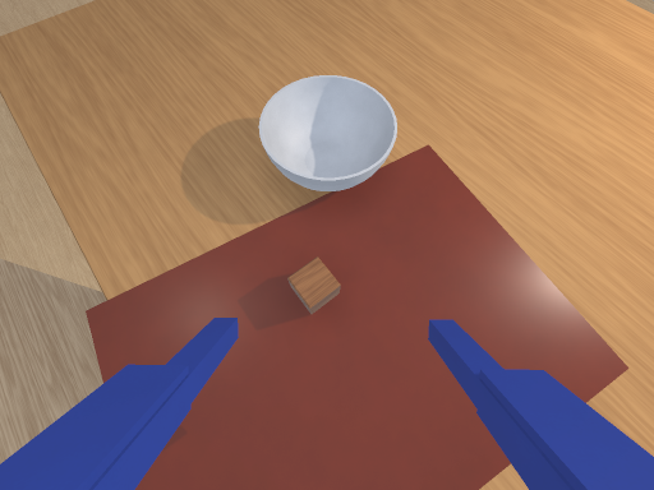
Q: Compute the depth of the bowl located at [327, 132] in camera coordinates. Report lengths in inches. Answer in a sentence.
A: The camera sees the bowl located at [327, 132] at a depth of 14.3 inches.
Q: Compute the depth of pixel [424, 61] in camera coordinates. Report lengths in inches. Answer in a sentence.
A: The distance from the camera to pixel [424, 61] is 16.8 inches.
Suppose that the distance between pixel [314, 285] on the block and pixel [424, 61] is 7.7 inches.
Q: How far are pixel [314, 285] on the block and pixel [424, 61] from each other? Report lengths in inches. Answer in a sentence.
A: Measured in 3D, the distance from pixel [314, 285] on the block to pixel [424, 61] is 7.7 inches.
